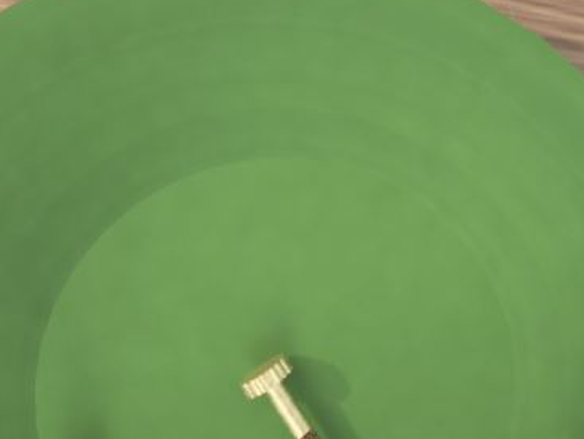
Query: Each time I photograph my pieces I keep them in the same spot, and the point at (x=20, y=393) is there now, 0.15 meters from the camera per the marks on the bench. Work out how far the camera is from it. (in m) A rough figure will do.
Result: The point at (x=20, y=393) sits 0.15 meters from the camera.
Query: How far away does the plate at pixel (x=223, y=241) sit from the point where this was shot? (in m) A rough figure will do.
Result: The range from the camera to the plate at pixel (x=223, y=241) is 0.14 meters.
